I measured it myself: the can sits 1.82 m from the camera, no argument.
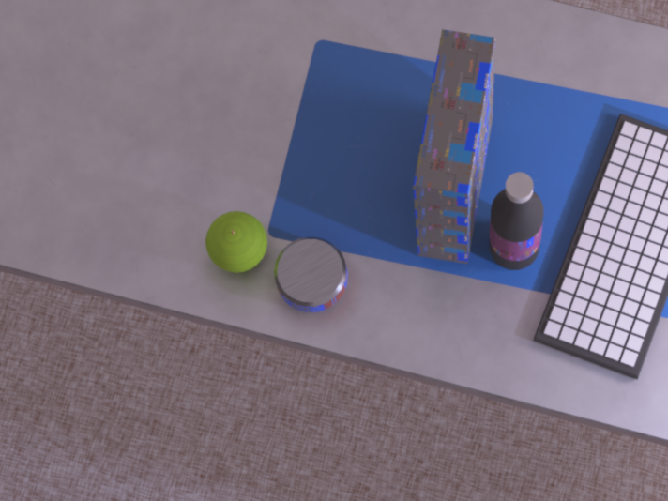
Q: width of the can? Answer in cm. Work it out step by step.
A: Distance from the camera = 182.0 cm (your figure)
Opposite edges: (275, 283), (346, 265)
Apparent span = √((346 − 275)² + (283 − 265)²) = 73 px
Focal length ≈ 2020 px
Physical span = distance from the camera × apparent span / focal length = 182.0 × 73 / 2020 = 6.6 cm
